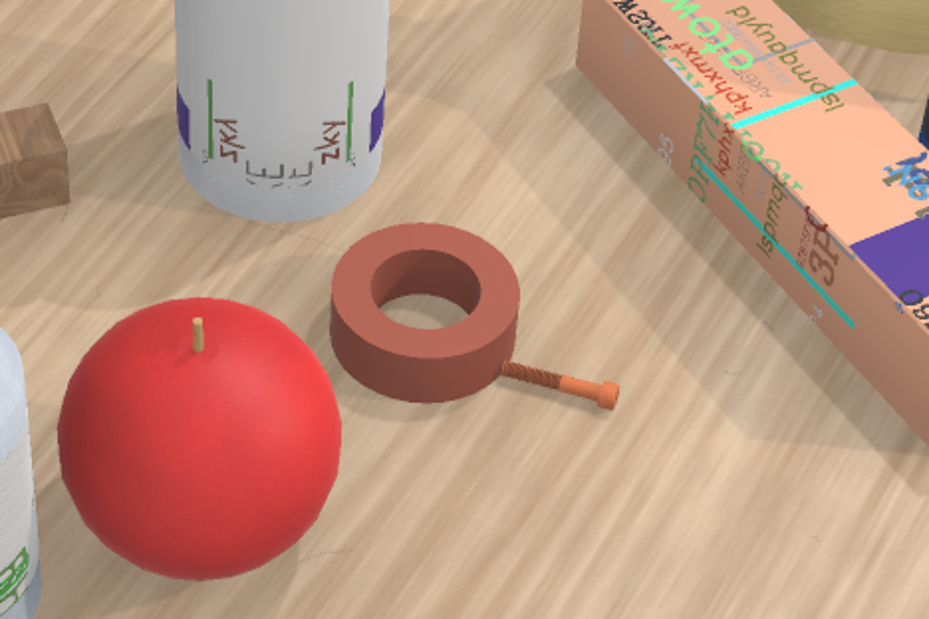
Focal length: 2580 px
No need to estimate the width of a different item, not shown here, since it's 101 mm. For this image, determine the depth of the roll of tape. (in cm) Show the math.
Actual size ≈ 5.3 cm
Edge pixels: (330, 312), (517, 312)
Apparent size = 517 - 330 = 187 px
Distance = focal length × actual size / apparent size = 2580 × 5.3 / 187 = 73.1 cm
